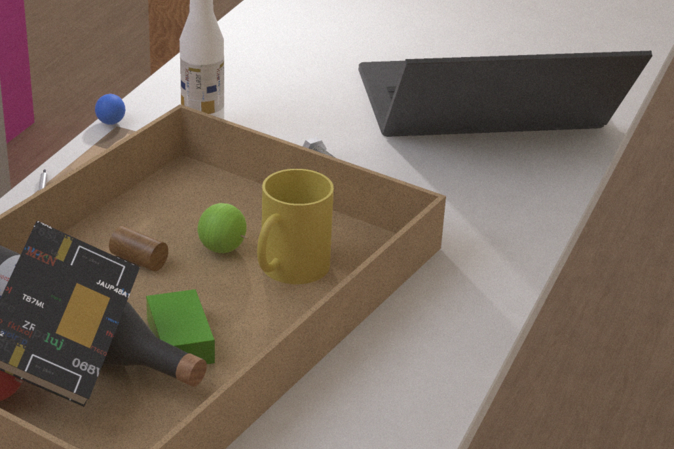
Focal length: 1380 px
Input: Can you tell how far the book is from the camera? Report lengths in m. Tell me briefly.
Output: About 1.4 metres from the camera.
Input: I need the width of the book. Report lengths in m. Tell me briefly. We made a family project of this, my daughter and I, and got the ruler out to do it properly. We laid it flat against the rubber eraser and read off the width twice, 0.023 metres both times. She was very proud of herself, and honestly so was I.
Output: Approximately 0.12 metres.
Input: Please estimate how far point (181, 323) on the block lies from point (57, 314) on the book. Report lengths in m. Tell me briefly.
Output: About 0.16 metres.
